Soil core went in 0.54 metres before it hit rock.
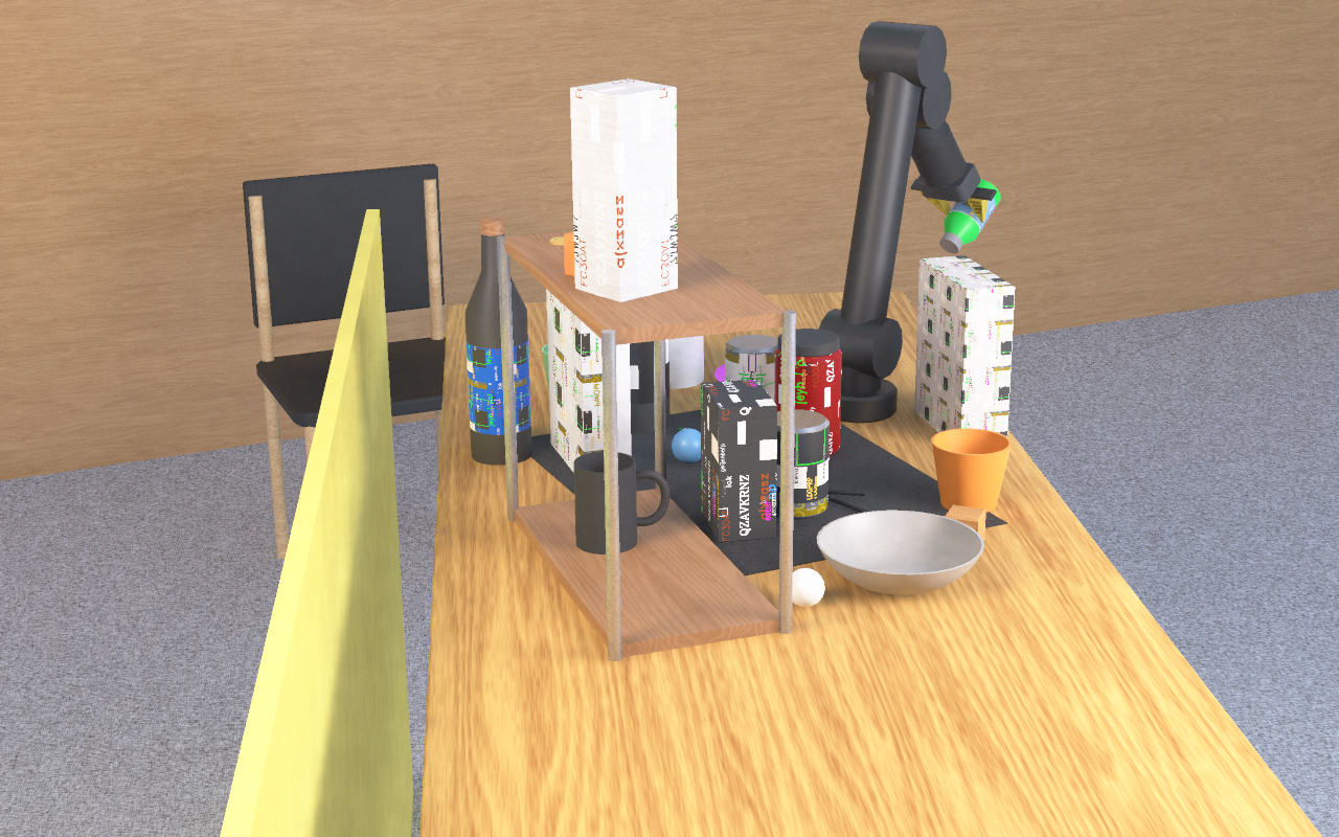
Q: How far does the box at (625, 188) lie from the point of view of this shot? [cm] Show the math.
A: Real span ≈ 9.9 cm
Opposite edges: (573, 190), (675, 190)
Apparent span = 675 − 573 = 102 px
Focal length ≈ 1970 px
Distance from the camera = focal length × real span / apparent span = 1970 × 9.9 / 102 = 191.2 cm
